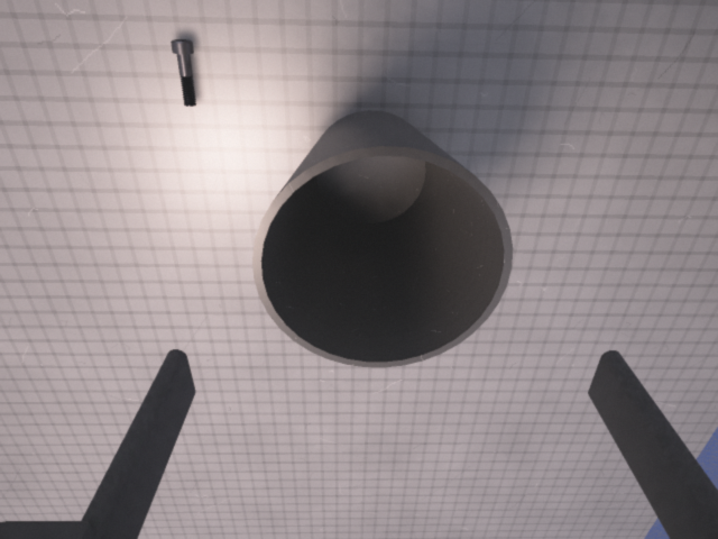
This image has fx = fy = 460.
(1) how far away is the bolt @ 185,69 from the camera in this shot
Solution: 21 cm
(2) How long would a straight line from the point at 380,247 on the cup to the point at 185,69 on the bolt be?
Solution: 12.4 cm
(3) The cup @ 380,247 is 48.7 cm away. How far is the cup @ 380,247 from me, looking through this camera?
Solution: 48.7 cm
